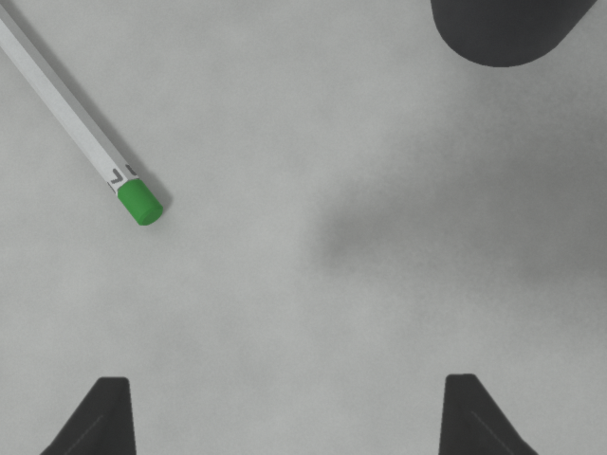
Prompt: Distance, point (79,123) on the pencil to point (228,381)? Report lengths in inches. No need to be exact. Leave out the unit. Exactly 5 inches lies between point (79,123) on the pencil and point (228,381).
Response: 5

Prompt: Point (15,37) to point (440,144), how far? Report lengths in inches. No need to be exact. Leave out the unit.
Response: 8

